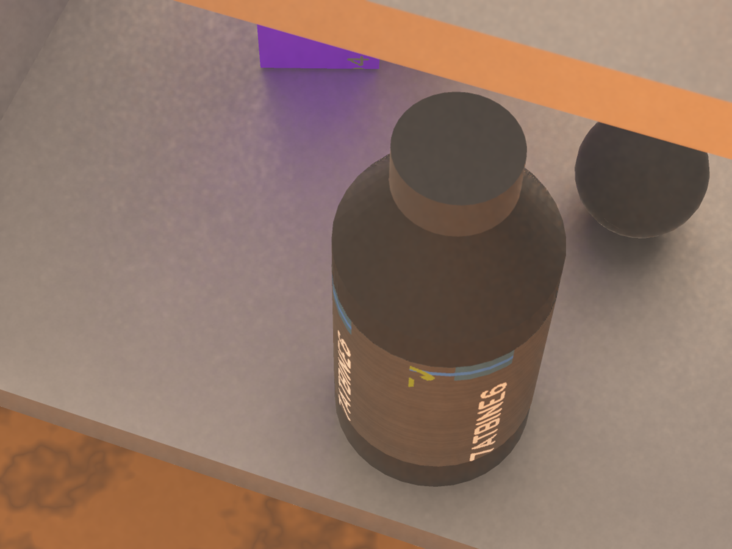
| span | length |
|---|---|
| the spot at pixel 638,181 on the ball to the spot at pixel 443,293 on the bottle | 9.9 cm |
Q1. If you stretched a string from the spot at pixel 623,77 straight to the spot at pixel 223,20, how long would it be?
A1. 25.6 cm

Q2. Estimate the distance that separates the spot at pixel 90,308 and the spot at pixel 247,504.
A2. 6.5 cm

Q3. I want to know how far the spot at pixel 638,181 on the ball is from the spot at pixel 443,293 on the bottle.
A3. 9.9 cm

